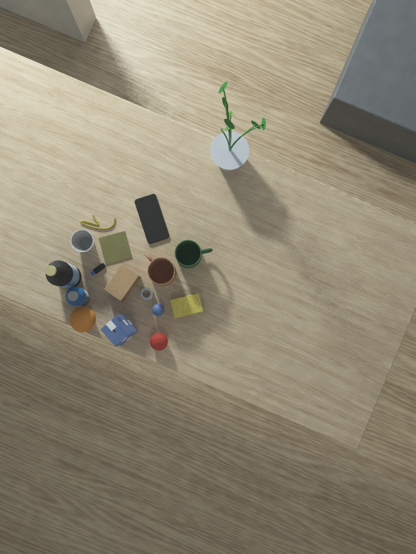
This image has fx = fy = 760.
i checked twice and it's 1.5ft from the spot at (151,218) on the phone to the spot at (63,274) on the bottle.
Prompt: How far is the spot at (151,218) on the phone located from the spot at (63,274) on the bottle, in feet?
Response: 1.5ft

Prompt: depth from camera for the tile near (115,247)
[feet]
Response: 9.7ft

